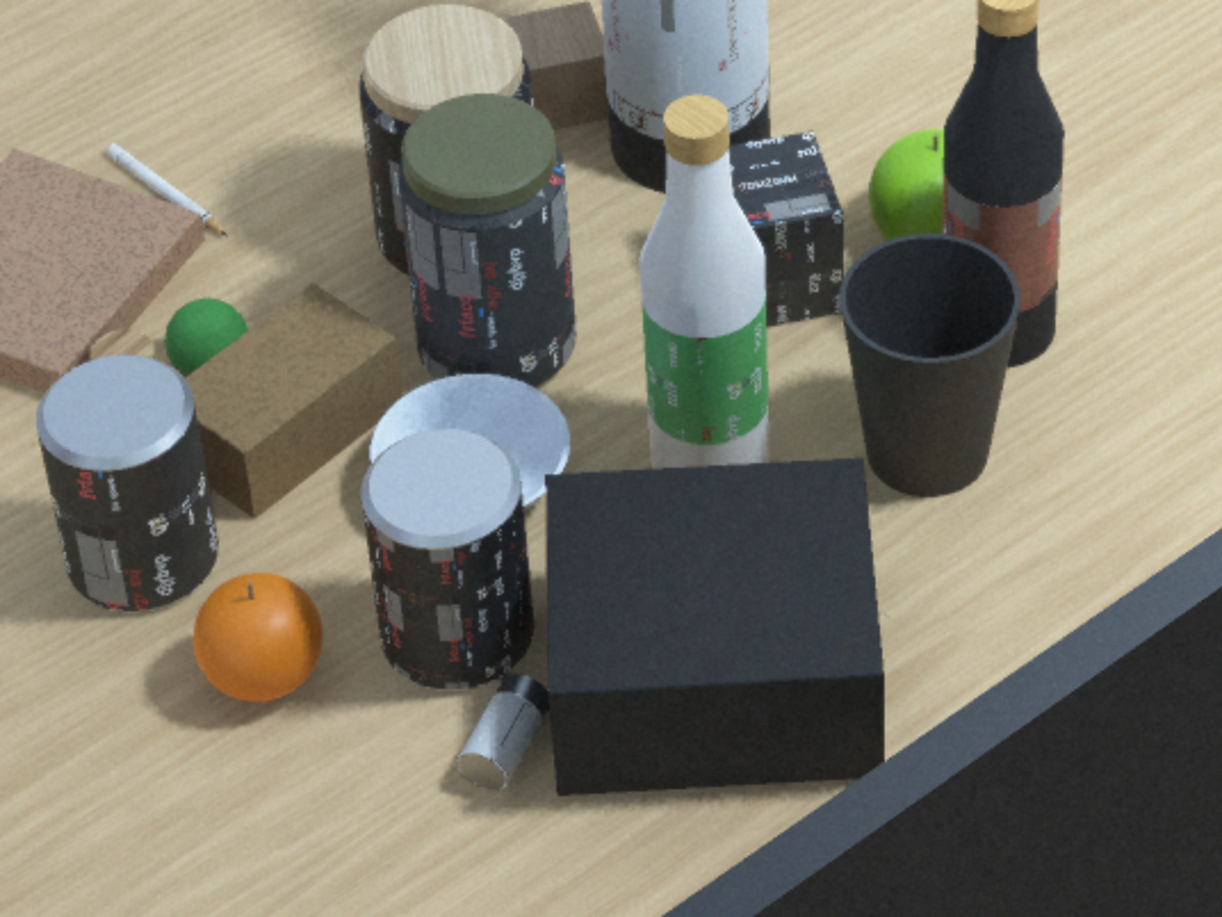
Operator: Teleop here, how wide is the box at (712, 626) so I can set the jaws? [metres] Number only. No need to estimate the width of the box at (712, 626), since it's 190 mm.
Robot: 0.19
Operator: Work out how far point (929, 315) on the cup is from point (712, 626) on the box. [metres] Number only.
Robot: 0.3
